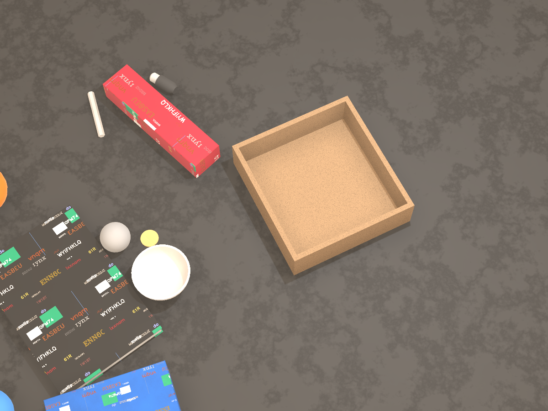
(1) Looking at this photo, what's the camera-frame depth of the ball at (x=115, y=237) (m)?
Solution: 1.37
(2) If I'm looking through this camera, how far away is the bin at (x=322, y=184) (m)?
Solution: 1.45
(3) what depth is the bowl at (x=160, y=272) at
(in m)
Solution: 1.39
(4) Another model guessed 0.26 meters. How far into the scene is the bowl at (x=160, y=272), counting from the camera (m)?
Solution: 1.39
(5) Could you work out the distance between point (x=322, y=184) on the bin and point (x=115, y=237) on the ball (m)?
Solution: 0.31
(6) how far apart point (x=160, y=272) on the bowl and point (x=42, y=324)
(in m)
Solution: 0.18
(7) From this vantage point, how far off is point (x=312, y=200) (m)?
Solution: 1.44
